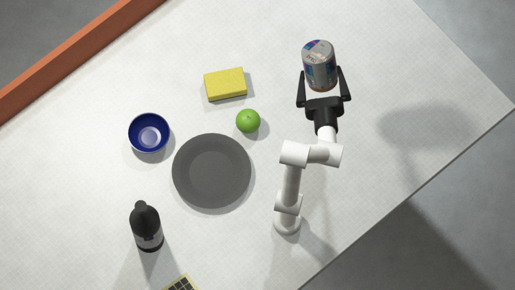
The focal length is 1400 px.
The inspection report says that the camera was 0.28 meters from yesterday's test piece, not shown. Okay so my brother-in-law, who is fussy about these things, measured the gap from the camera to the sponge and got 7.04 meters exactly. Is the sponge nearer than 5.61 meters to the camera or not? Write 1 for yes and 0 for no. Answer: 0
